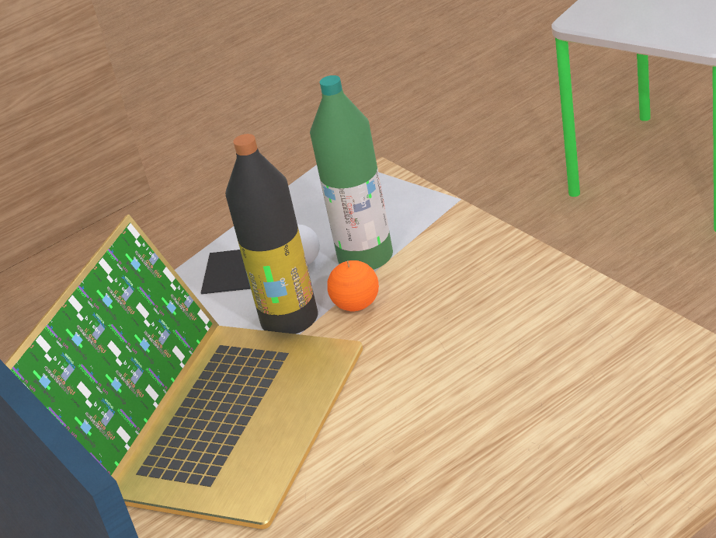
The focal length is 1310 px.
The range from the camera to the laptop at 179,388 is 6.1 feet.
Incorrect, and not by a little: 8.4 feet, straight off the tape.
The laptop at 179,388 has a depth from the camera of 8.4 feet.
